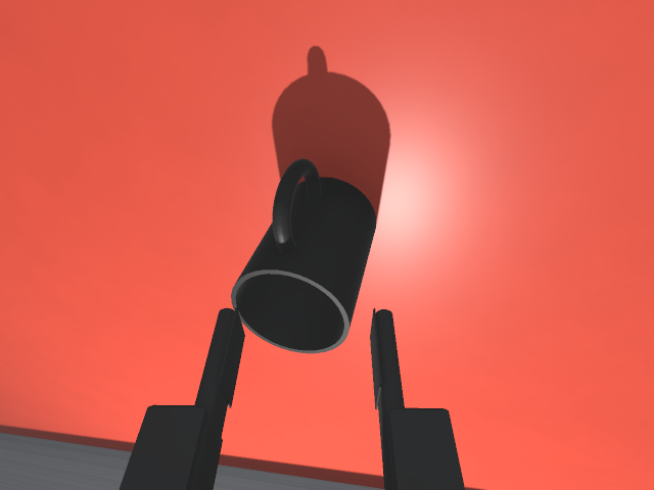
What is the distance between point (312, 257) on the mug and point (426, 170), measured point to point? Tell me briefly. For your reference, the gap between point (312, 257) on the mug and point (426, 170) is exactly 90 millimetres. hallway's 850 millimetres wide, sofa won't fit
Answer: 90 millimetres
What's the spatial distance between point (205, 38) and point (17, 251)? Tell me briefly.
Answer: I get 333 millimetres.
